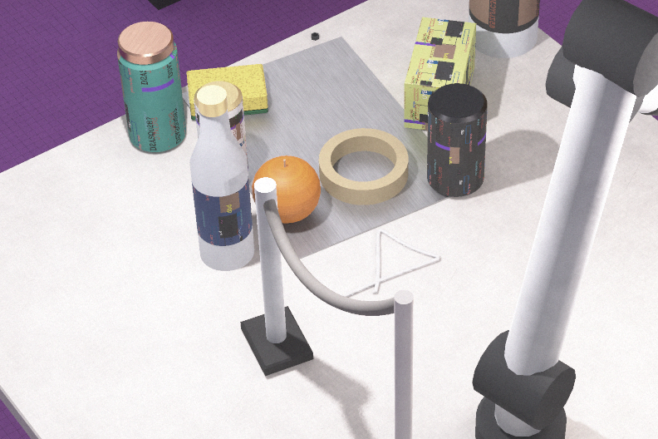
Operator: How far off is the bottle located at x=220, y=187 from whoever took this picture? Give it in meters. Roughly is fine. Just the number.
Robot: 1.8
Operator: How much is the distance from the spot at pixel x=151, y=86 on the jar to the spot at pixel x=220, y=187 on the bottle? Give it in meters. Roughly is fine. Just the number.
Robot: 0.2
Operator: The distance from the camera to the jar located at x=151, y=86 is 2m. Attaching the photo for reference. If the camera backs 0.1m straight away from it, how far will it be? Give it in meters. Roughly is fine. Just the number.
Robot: 2.1
